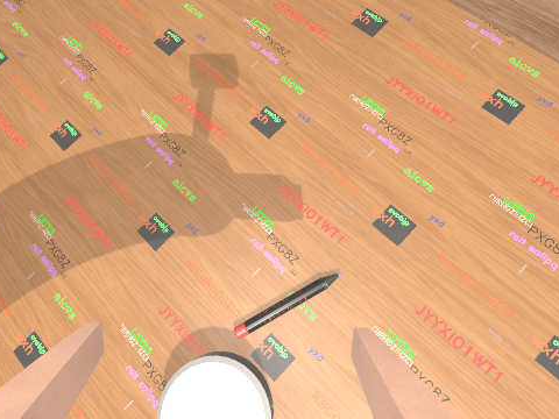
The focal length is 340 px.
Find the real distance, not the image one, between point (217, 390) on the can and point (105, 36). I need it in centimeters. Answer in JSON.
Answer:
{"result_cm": 39.2}
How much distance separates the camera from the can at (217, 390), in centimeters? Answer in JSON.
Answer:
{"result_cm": 24.6}
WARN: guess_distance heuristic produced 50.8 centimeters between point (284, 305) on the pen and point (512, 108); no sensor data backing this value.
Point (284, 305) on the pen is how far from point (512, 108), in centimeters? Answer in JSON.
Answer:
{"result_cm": 27.6}
